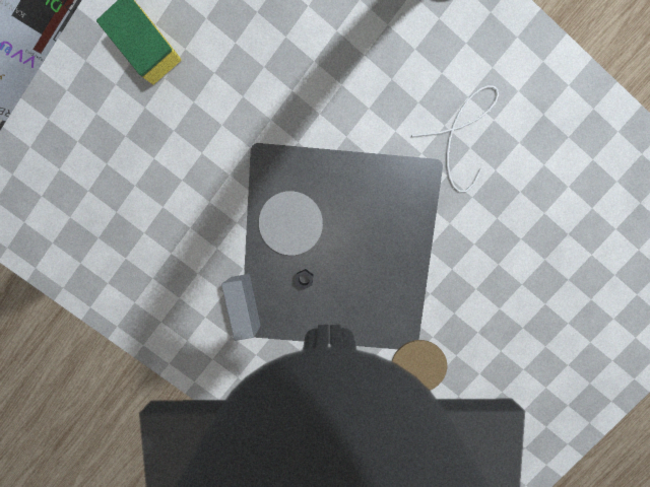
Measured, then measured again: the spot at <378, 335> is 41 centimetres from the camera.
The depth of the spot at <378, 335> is 41 centimetres.
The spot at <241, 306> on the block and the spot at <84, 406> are 160 centimetres apart.
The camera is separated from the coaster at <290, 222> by 39 centimetres.
